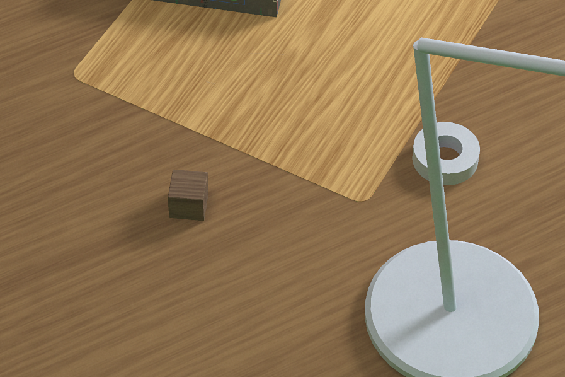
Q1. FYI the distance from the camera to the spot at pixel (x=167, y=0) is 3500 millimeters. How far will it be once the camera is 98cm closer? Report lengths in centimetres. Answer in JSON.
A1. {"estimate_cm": 252}

